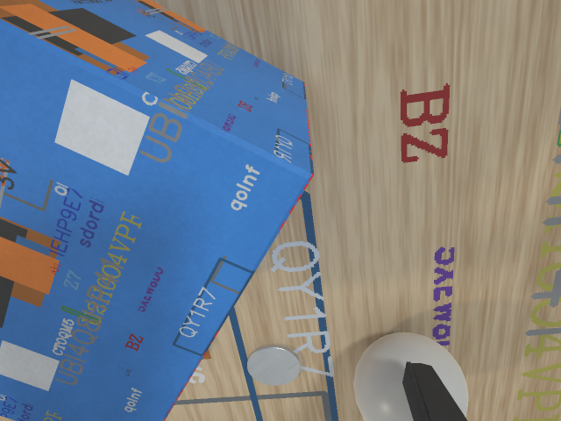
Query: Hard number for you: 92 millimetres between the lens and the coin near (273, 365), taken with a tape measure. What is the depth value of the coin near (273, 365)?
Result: 92 millimetres
